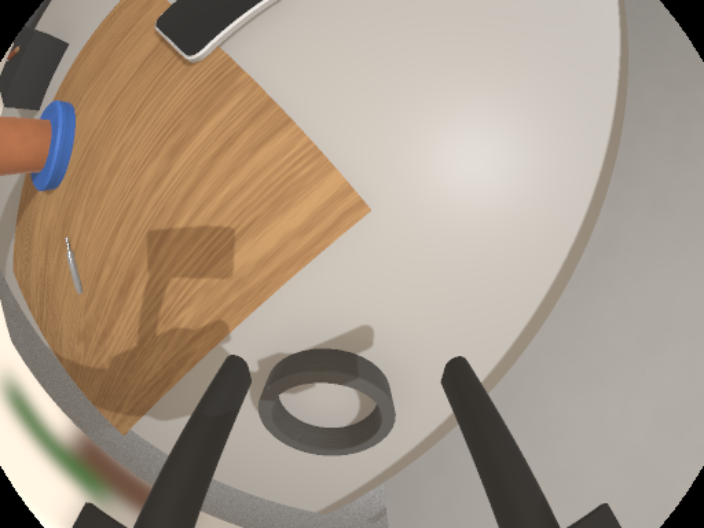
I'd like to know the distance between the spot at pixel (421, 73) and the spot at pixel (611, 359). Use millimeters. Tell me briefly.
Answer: About 312 mm.
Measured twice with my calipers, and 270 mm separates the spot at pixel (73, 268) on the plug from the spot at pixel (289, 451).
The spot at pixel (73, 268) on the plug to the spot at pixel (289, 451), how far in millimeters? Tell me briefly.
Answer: 270 mm
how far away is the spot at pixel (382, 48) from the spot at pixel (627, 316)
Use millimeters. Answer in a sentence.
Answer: It comes to 330 mm.
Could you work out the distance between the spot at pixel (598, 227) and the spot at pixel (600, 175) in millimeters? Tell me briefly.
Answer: 162 mm
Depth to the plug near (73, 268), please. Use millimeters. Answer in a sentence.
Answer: The camera is 129 mm from the plug near (73, 268).
